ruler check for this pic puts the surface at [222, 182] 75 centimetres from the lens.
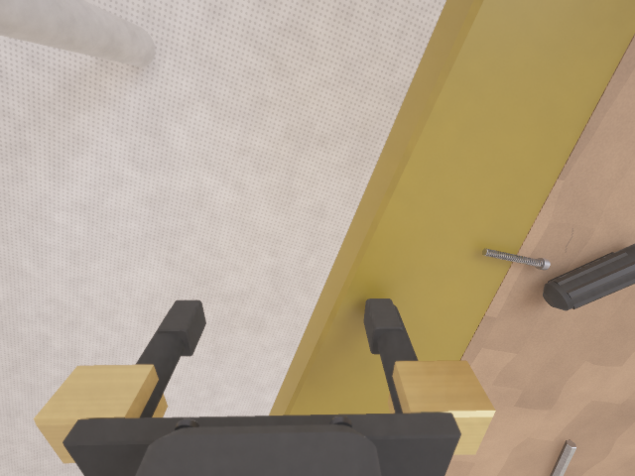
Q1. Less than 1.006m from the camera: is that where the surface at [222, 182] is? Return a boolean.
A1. true

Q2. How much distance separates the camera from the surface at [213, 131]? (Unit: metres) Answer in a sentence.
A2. It's 0.699m away.

